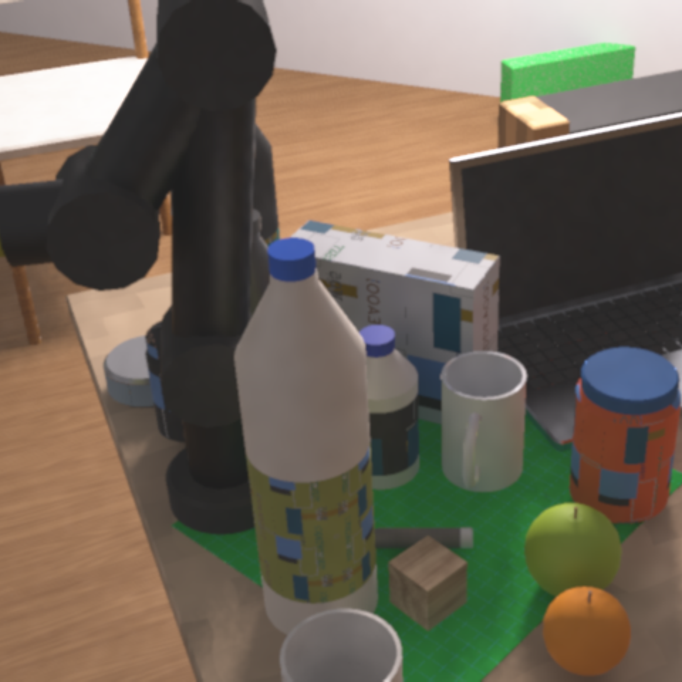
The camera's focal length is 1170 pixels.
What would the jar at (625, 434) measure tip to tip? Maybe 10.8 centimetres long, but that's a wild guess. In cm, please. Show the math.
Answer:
Distance from the camera ≈ 96.2 cm
Edges: (619, 523), (632, 349)
Apparent span = √((632 − 619)² + (523 − 349)²) = 174 px
Physical span = distance from the camera × apparent span ÷ focal length = 96.2 × 174 ÷ 1170 = 14.3 cm
